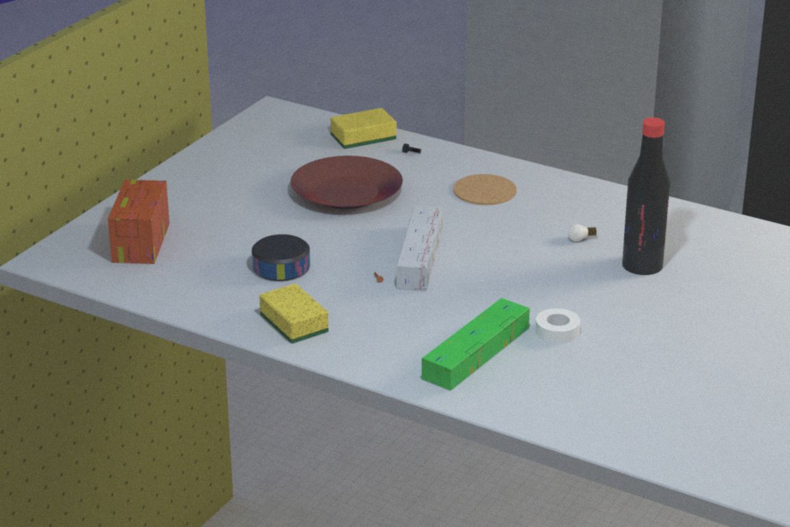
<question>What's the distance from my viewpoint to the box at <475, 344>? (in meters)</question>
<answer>2.34 metres</answer>
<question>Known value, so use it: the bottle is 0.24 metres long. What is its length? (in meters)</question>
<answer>0.24 metres</answer>
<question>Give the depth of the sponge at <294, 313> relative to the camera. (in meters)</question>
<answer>2.44 metres</answer>
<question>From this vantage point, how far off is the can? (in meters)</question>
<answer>2.57 metres</answer>
